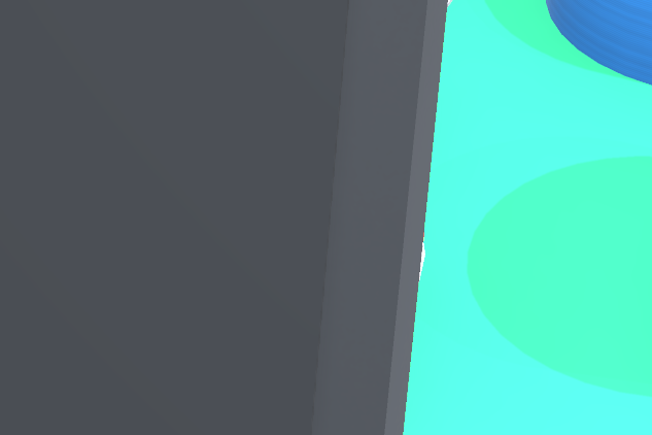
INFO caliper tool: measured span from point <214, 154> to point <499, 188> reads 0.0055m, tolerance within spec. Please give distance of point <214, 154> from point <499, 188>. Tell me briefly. Roughly 0.24m. The 0.0055m figure must have the wrong number or unit.
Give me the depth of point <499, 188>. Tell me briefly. I'd estimate 0.48m.
